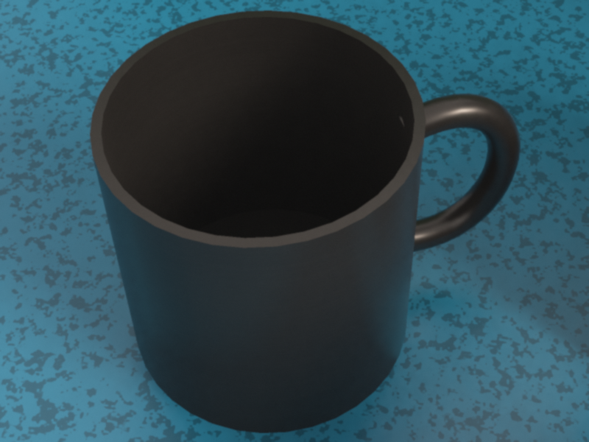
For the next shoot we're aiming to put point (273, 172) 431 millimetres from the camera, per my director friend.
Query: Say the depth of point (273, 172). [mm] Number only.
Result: 369
